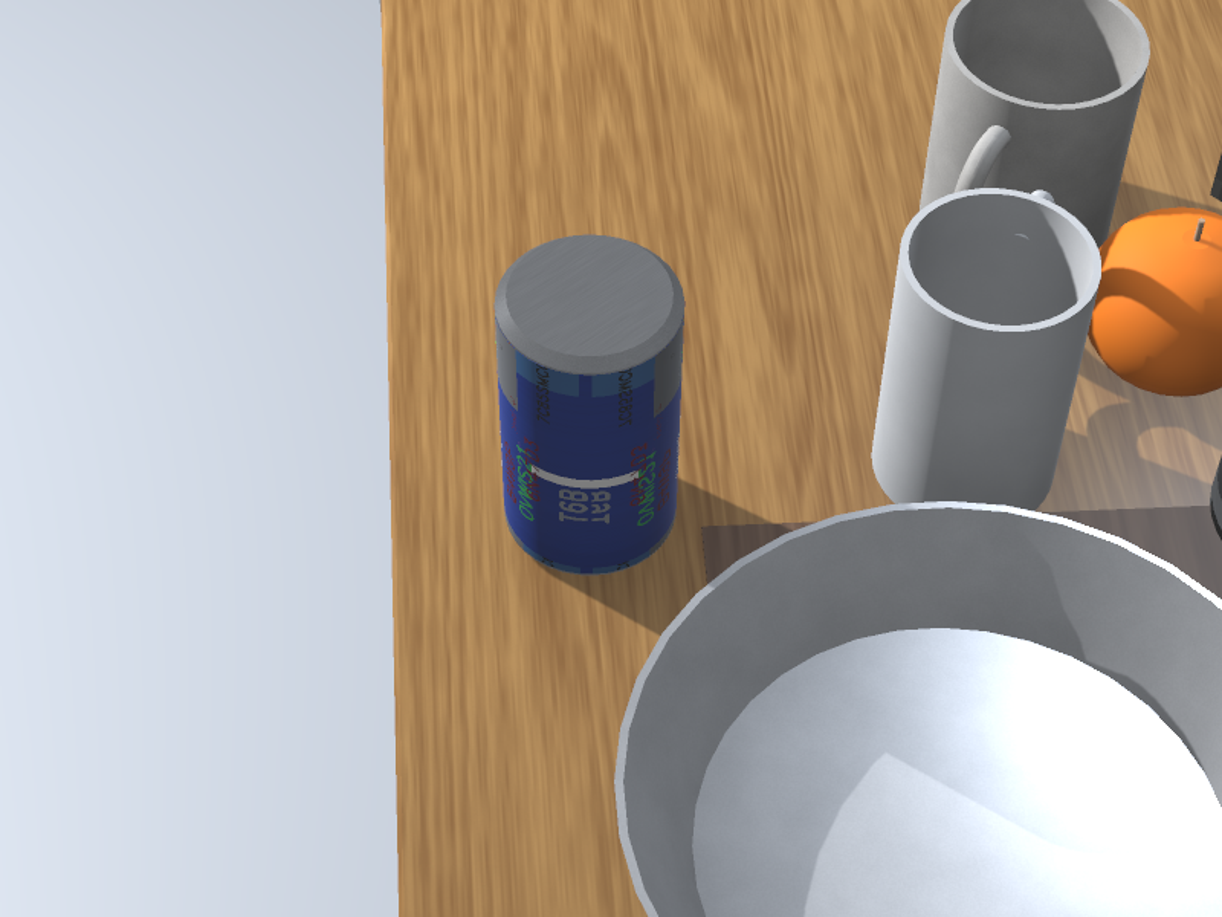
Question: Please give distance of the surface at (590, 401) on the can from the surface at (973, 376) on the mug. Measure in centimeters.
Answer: It's about 13.9 cm.

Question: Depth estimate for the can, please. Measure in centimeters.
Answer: Its depth is about 80.8 cm.

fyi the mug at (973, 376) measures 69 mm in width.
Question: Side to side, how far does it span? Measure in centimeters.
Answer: According to the information above, 6.9 cm.

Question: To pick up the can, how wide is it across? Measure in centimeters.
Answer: 6.4 cm

